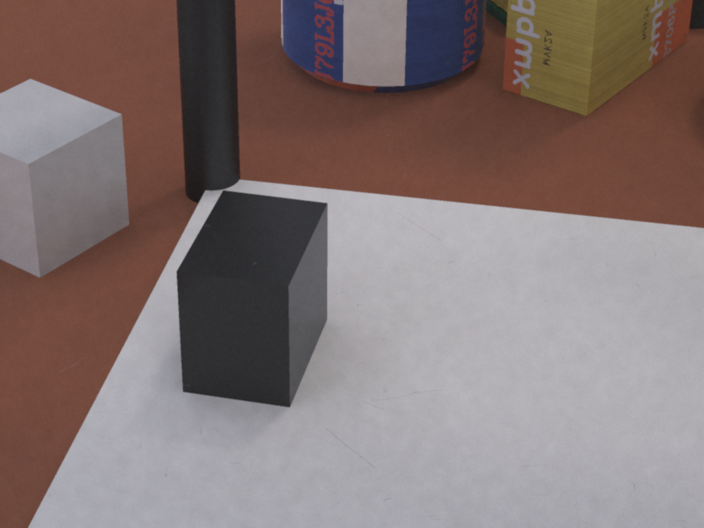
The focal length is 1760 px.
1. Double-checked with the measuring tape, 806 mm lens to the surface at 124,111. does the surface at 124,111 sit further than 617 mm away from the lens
yes
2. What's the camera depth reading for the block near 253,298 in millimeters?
about 585 mm
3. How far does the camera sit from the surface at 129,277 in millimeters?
about 688 mm
